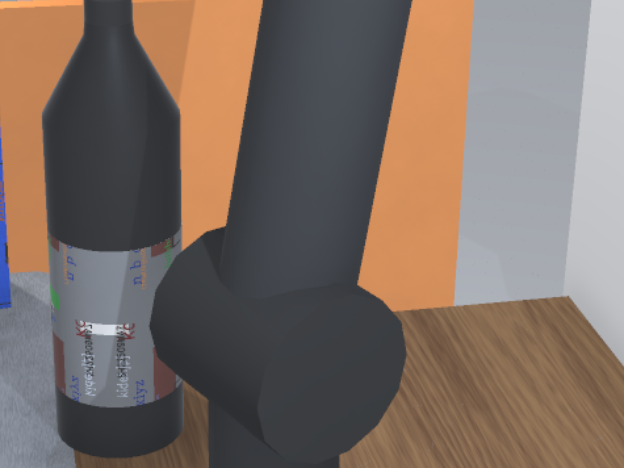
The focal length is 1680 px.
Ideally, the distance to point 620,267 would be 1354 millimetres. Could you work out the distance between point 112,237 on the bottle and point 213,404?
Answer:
183 millimetres
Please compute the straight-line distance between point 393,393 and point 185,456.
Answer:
266 millimetres
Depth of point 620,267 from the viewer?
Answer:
1257 millimetres
